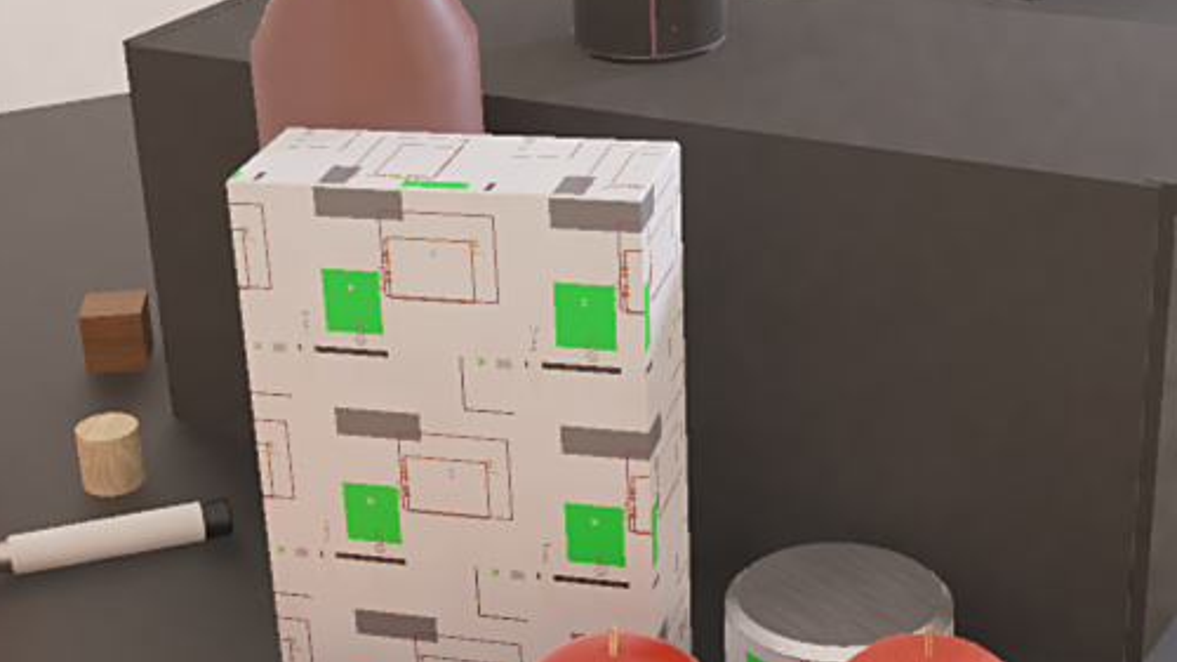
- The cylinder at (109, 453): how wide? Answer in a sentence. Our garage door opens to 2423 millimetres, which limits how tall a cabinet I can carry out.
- For the cylinder at (109, 453), the width is 27 millimetres.
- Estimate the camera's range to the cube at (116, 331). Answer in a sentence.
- The camera sees the cube at (116, 331) at a depth of 1133 millimetres.
